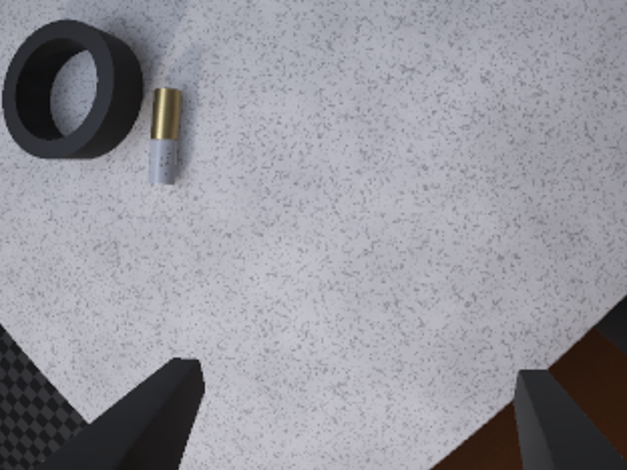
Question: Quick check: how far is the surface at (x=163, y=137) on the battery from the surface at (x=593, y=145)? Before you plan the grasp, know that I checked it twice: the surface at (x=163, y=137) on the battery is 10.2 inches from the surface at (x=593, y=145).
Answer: 10.2 inches.

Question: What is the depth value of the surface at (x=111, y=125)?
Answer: About 13 inches.

